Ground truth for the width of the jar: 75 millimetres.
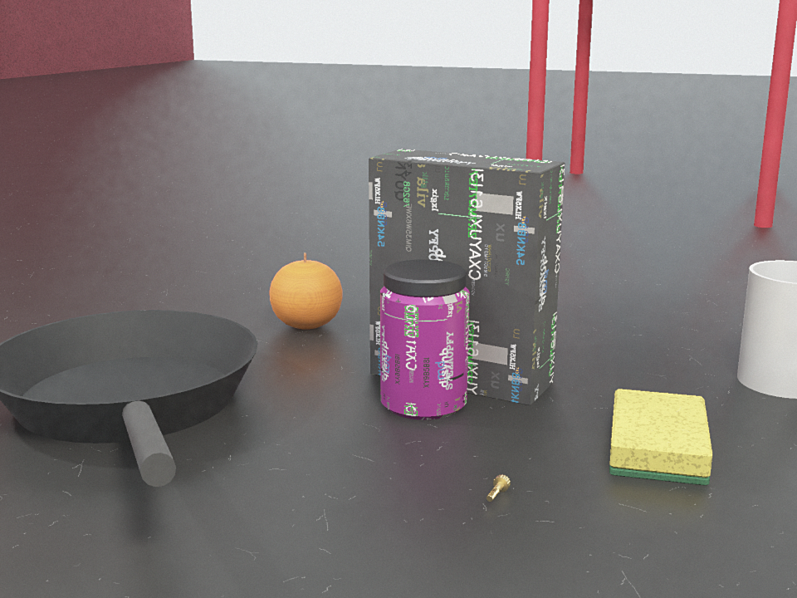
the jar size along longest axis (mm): 140
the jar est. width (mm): 75
